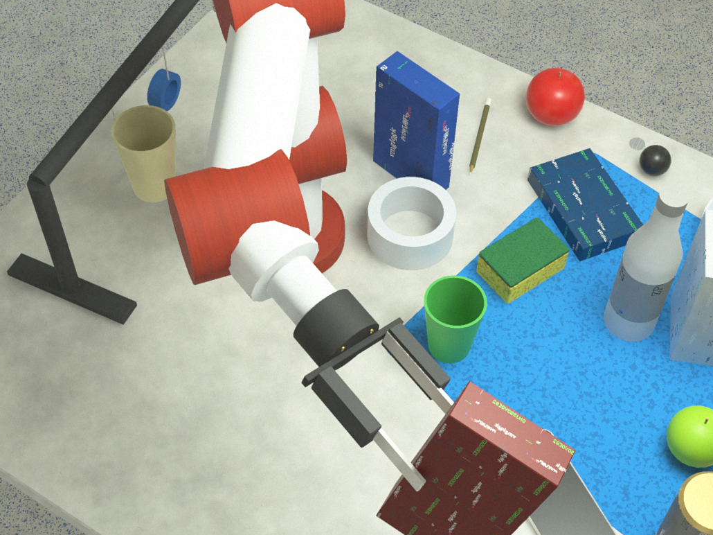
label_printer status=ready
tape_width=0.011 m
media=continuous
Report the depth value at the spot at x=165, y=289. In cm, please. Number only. 141.6
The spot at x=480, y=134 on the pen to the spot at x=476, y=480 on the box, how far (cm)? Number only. 70
